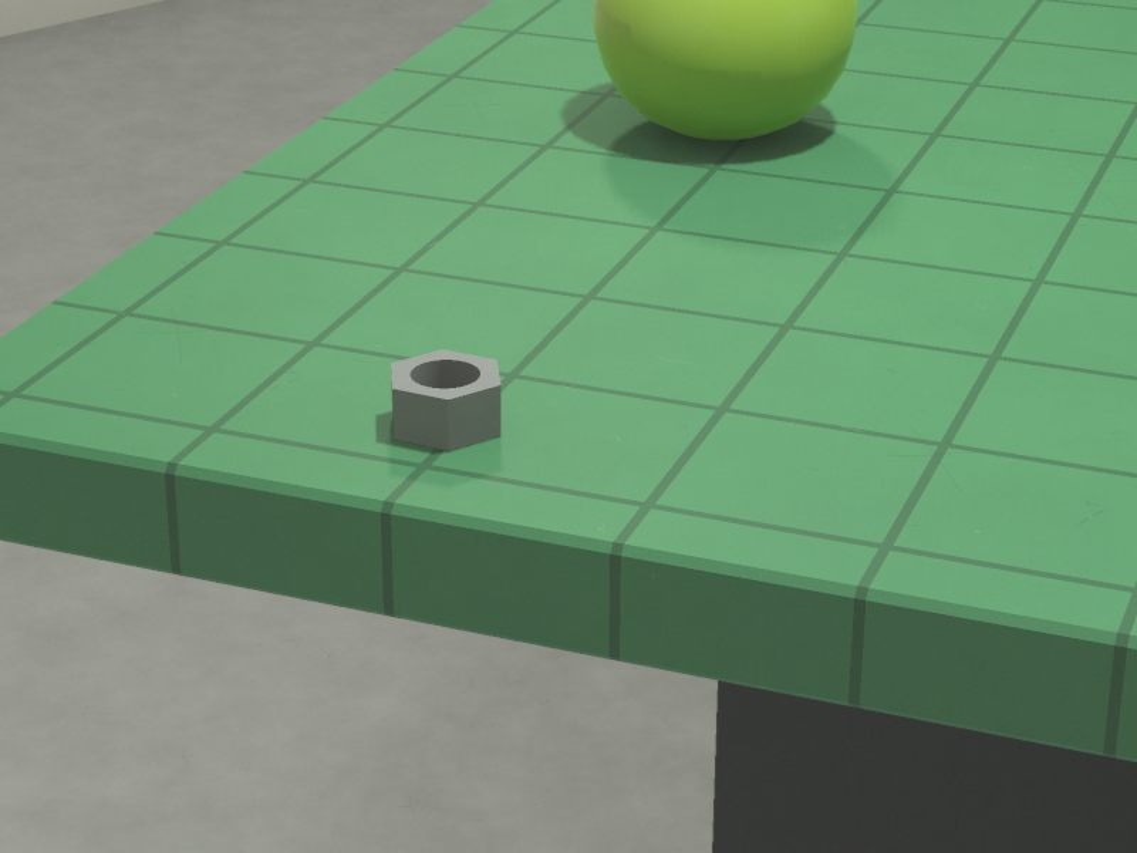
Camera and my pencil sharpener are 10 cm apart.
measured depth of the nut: 61 cm.
